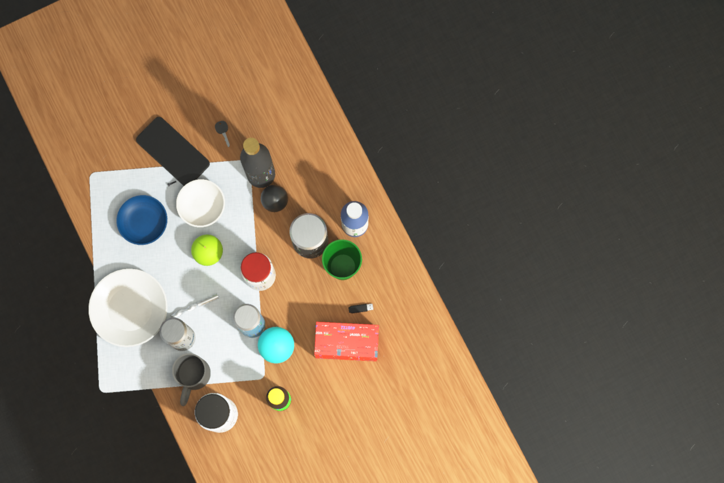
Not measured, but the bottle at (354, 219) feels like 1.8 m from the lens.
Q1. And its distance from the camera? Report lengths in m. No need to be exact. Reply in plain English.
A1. The distance from the camera to the bottle at (354, 219) is 2.5 m.

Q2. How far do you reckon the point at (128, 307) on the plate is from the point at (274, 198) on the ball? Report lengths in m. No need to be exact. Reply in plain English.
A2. The 3D distance between the point at (128, 307) on the plate and the point at (274, 198) on the ball comes to 0.4 m.

